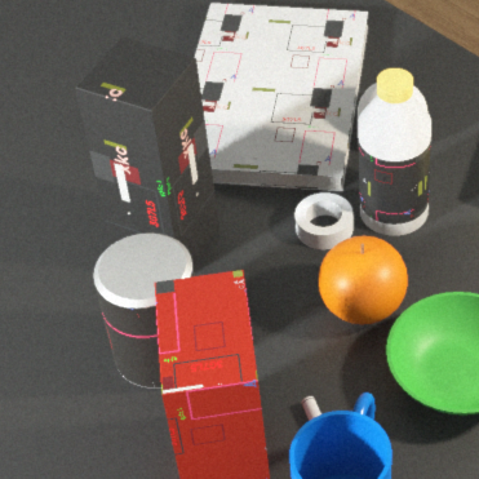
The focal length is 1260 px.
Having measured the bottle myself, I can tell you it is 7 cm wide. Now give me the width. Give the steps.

Actual span = 7.0 cm (from the question)
So the width is 7.0 cm.
